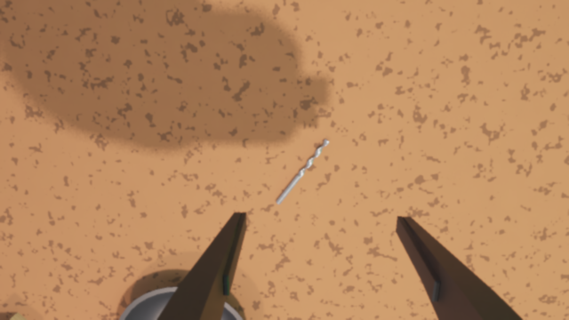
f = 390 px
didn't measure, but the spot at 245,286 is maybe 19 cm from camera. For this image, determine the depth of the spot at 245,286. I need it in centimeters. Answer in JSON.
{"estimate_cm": 26}
